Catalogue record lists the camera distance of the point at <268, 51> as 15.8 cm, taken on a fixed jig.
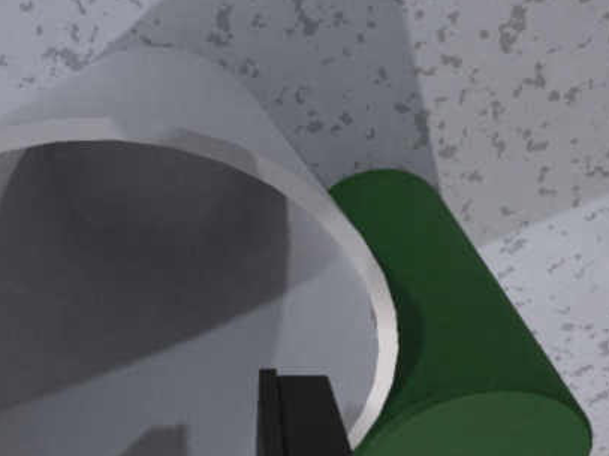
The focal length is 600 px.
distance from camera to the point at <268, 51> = 15.8 cm
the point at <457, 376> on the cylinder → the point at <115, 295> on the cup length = 9.5 cm
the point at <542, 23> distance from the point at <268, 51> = 7.2 cm
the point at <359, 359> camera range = 11.2 cm
